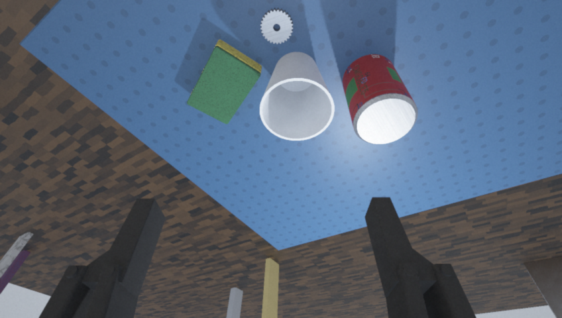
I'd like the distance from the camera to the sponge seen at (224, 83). 0.386 m.
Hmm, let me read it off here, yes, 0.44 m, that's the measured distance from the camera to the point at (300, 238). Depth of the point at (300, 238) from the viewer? 0.44 m.
